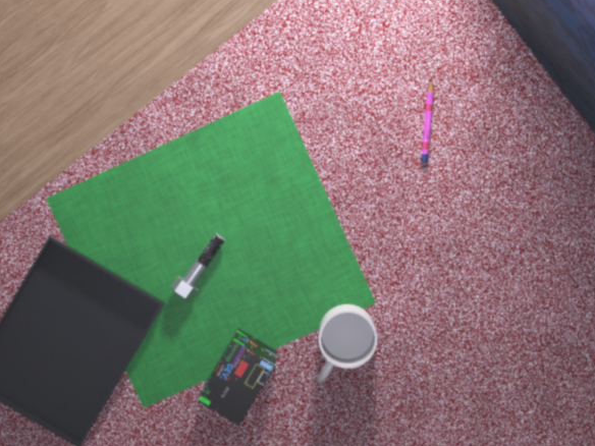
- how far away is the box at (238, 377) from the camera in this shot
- 2.6 m
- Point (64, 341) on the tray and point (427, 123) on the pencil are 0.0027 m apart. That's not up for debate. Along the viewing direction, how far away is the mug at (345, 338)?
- 2.76 m
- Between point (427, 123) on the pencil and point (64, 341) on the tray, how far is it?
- About 0.59 m, going by the photo. Is 0.0027 m a typo?
